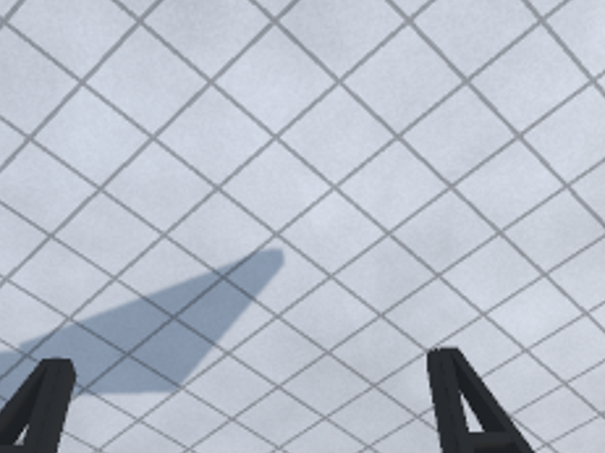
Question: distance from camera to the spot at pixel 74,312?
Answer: Around 193mm.

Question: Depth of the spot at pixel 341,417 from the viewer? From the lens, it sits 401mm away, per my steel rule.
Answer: 401mm.

